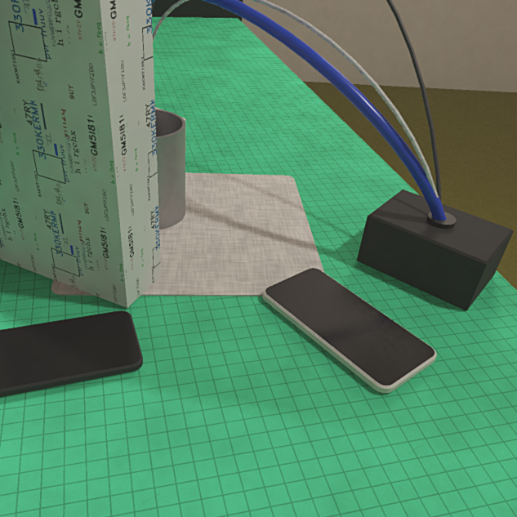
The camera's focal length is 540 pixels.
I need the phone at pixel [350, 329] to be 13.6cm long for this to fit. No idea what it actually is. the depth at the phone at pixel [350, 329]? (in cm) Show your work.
True size ≈ 15.5 cm
Edge pixels: (279, 282), (413, 375)
Size in the image = √((413 - 279)² + (375 - 282)²) = 163 px
Depth = focal length · true size / size in the image = 540 · 15.5 / 163 = 51.3 cm
